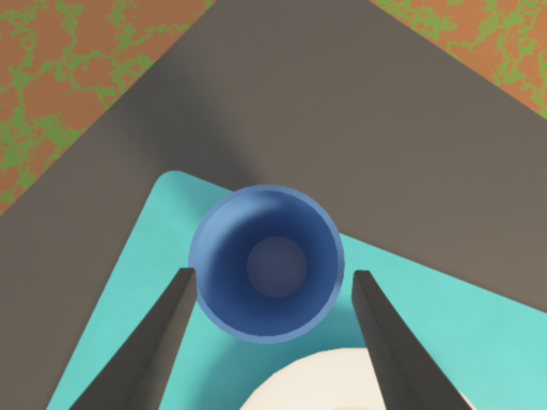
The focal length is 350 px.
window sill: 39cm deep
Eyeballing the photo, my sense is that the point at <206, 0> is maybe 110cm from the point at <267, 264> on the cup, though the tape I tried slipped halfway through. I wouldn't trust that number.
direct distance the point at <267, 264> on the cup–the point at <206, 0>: 105cm
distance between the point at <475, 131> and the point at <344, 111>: 10cm
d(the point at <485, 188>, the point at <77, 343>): 33cm
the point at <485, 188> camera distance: 26cm
